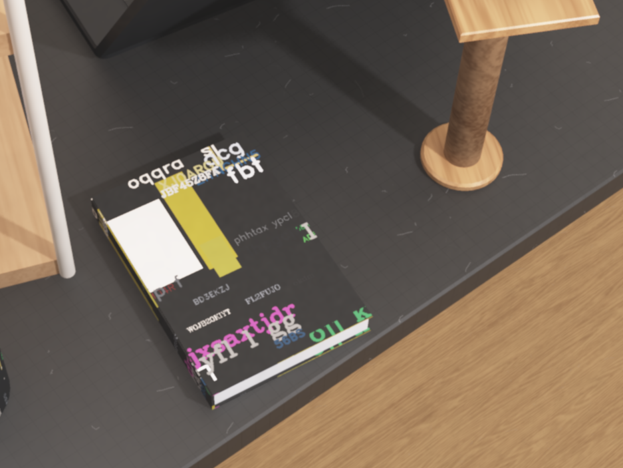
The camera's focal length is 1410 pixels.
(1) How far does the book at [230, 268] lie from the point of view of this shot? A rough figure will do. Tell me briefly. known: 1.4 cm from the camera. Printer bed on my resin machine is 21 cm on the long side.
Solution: It looks closer to 96 cm, so I'd double-check that 1.4 cm.
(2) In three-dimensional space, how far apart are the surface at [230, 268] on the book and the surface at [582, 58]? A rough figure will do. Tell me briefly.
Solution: My estimate is 34 cm.
